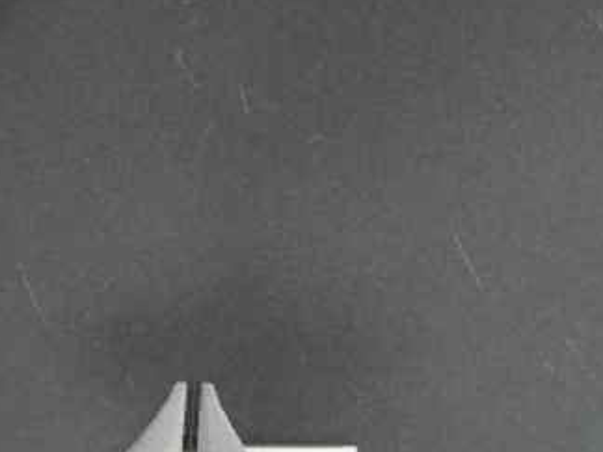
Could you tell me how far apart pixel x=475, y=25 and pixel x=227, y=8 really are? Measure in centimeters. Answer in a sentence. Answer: The Euclidean distance from pixel x=475, y=25 to pixel x=227, y=8 measures 9.2 centimeters.
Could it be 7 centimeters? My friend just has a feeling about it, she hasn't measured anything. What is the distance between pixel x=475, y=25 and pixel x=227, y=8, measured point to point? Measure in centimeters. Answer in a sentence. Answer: Pixel x=475, y=25 and pixel x=227, y=8 are 9.2 centimeters apart.
